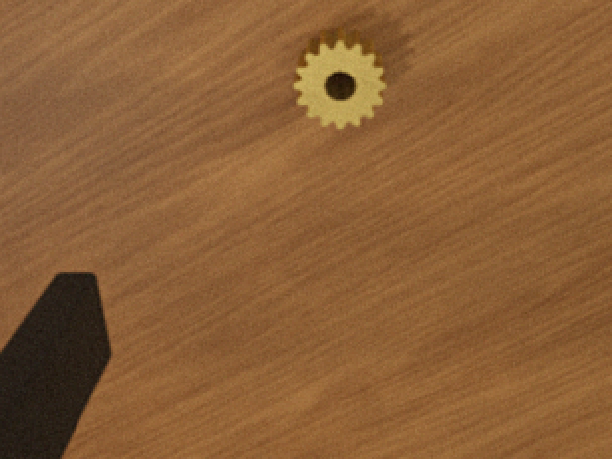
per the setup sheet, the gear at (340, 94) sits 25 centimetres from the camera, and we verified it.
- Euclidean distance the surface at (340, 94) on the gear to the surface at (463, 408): 16 centimetres
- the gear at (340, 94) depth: 25 centimetres
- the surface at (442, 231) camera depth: 28.8 centimetres
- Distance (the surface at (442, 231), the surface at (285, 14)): 10.2 centimetres
